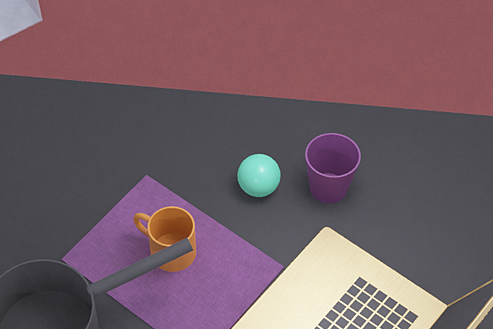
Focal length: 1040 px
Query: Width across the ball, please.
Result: 0.07 meters.
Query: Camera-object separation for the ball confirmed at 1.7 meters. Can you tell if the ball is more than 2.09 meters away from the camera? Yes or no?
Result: No.
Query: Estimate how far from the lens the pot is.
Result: 1.65 meters.
